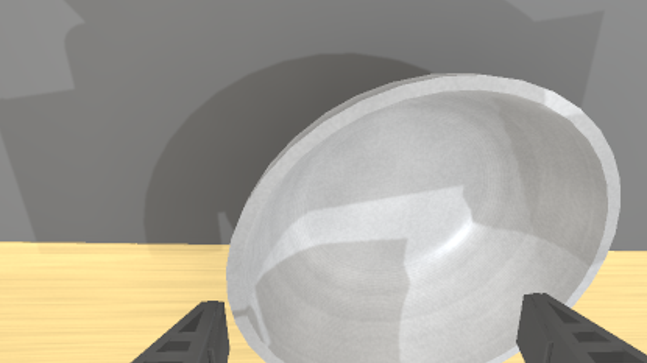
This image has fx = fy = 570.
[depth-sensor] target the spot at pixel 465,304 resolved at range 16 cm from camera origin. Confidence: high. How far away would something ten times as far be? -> 160 cm
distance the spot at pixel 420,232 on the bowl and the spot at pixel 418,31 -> 5.6 cm
